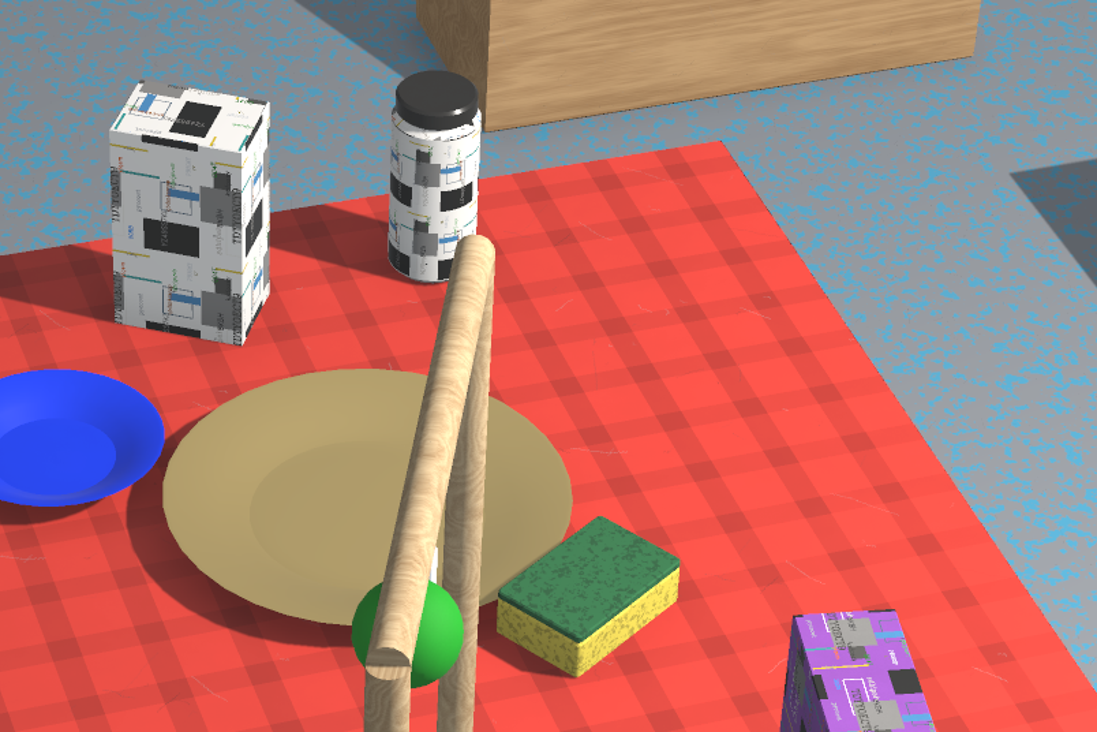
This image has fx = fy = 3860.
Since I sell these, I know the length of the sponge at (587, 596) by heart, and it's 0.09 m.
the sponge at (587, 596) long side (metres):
0.09
